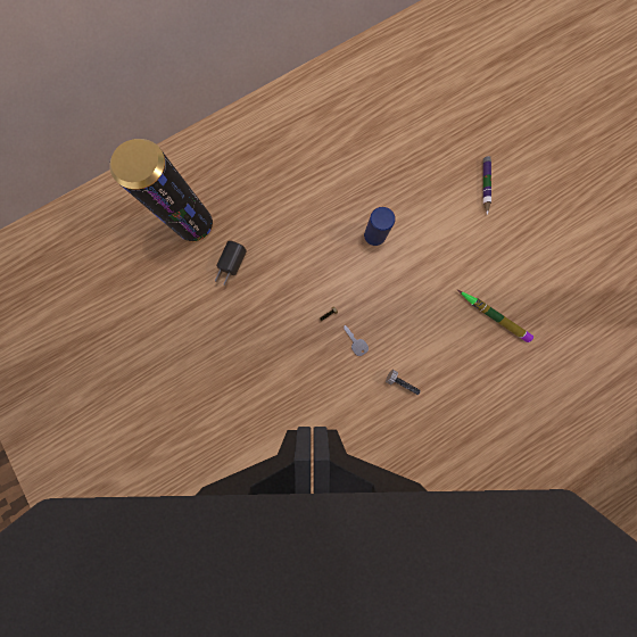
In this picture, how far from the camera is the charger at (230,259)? 372 millimeters
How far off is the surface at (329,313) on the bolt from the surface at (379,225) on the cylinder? 126 millimeters
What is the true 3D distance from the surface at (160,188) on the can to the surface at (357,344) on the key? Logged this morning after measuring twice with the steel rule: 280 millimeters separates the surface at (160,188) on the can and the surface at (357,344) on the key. 280 millimeters
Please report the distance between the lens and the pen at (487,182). 398 millimeters
